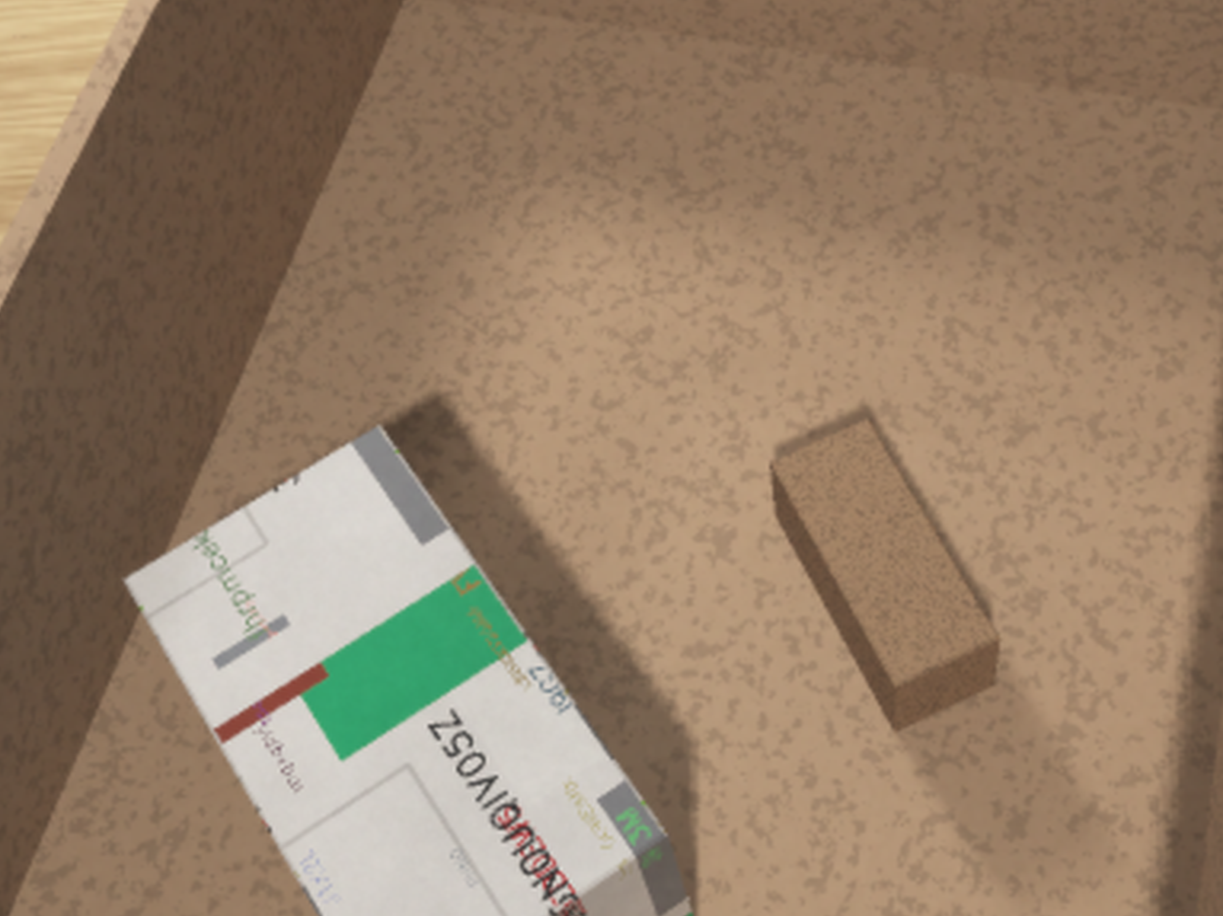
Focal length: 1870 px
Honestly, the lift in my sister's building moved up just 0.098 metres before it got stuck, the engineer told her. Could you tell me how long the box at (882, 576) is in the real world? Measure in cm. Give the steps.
Depth ≈ 47.3 cm
Endpoints: (815, 446), (955, 700)
Size in the image = √((955 - 815)² + (700 - 446)²) = 290 px
Real size = depth · size in the image / focal length = 47.3 · 290 / 1870 = 7.3 cm
